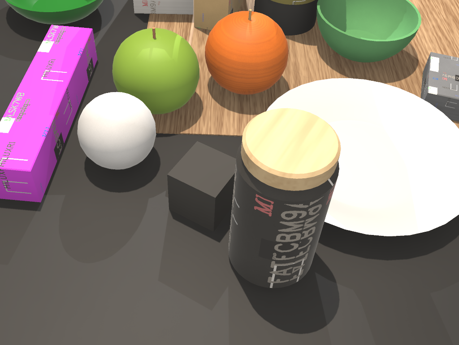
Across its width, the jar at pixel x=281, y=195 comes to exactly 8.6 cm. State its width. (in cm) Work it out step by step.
Physical size: about 8.6 cm (your figure)
So the width is 8.6 cm.
